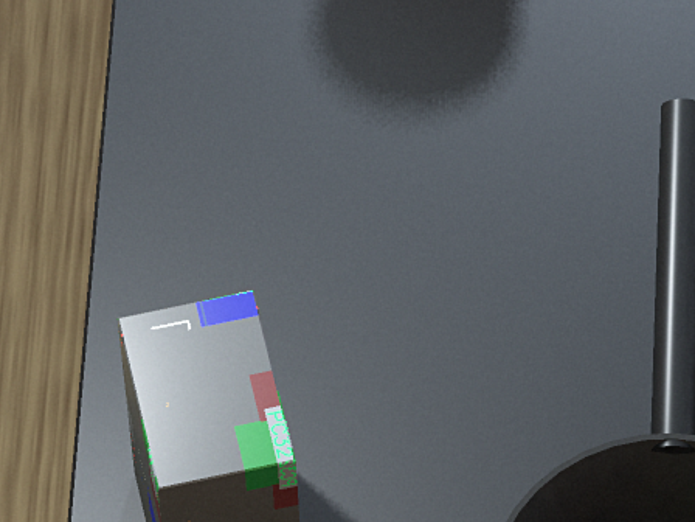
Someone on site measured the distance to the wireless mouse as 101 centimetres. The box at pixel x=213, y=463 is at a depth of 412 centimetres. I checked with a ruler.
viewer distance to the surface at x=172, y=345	416 centimetres
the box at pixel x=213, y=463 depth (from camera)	412 centimetres
